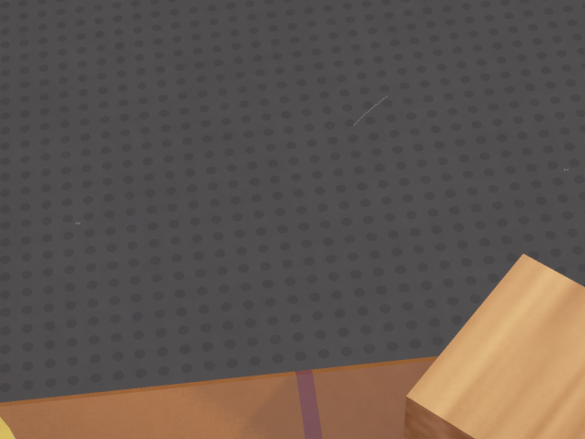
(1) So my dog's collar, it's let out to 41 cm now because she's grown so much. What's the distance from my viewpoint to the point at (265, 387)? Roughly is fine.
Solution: 24 cm
